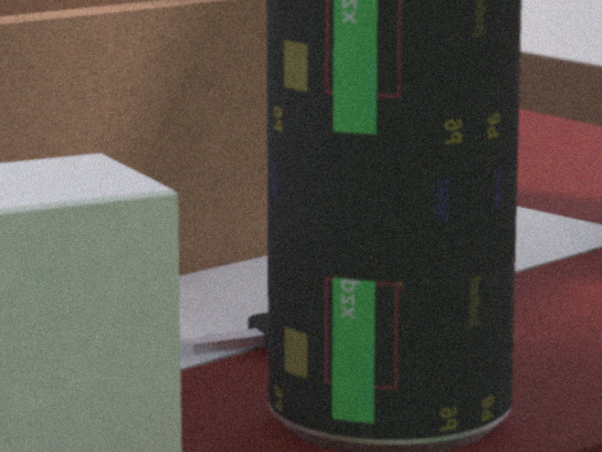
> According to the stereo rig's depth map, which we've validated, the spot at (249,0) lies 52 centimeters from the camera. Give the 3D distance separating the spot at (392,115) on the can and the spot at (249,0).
~16 centimeters
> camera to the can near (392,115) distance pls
~37 centimeters
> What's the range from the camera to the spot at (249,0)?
52 centimeters
